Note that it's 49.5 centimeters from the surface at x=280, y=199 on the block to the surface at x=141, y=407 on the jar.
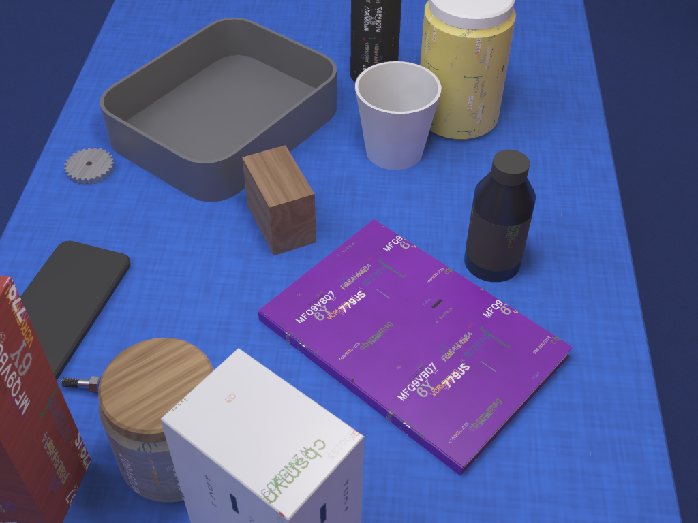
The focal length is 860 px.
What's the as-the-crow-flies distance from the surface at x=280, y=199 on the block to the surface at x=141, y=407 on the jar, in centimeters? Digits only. 49.5
